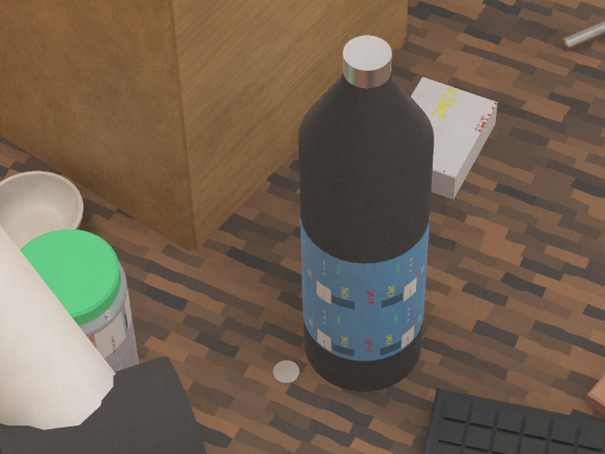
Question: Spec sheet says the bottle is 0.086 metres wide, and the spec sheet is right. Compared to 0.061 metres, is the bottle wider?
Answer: yes

